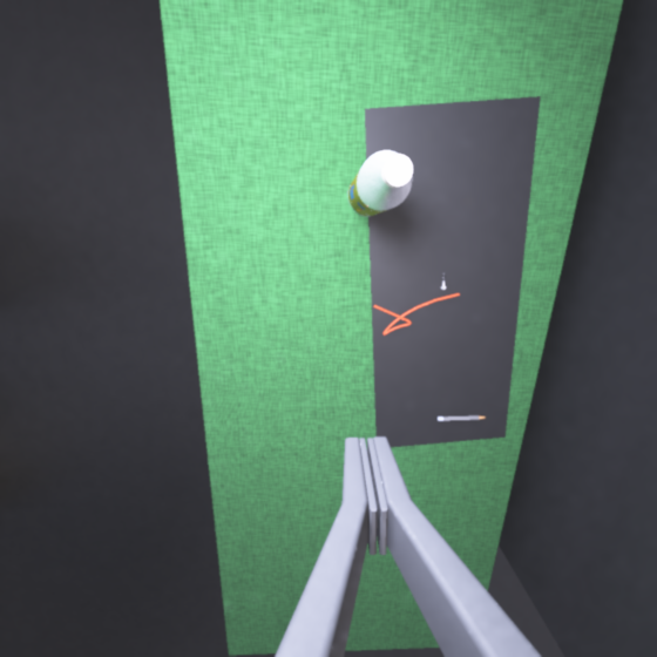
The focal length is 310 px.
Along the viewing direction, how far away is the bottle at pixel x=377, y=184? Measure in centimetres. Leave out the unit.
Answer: 35.8
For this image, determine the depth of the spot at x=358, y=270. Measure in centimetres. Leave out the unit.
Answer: 55.8
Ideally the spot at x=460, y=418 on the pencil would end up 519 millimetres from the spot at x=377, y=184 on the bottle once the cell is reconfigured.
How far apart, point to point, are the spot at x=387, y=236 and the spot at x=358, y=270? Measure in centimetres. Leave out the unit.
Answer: 7.7
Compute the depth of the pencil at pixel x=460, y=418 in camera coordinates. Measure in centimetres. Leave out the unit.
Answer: 64.4
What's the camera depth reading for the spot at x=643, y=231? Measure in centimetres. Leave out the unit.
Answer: 65.9
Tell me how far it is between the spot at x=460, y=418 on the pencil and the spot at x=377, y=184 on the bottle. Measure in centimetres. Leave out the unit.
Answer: 50.3
